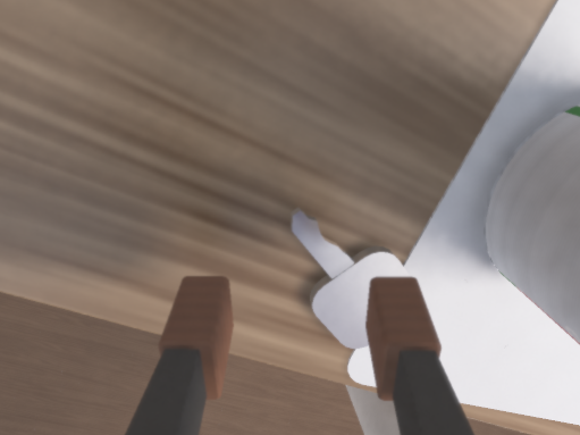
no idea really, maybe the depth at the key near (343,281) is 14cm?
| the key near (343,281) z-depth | 10.9cm |
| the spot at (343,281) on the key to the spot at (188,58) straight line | 6.2cm |
